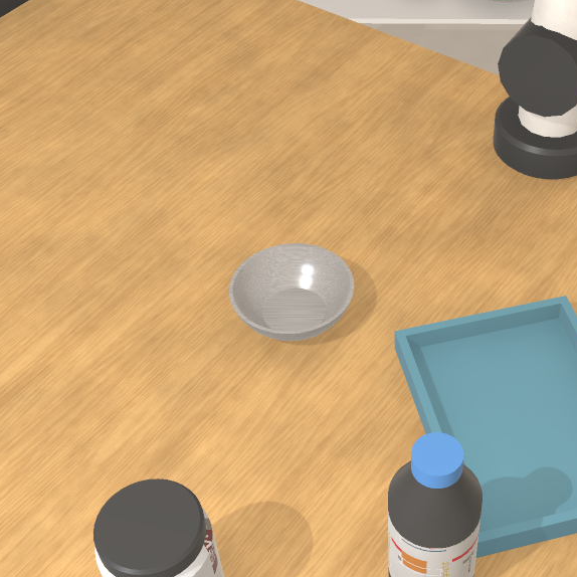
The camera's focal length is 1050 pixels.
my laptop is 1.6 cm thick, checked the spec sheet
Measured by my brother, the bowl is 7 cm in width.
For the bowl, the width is 7 cm.
